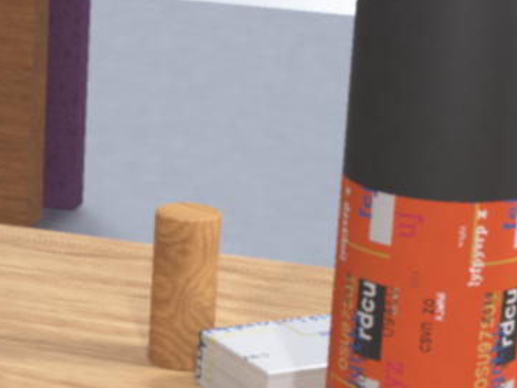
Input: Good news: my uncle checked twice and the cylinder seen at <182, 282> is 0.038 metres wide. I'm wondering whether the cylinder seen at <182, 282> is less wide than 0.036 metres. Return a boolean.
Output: False
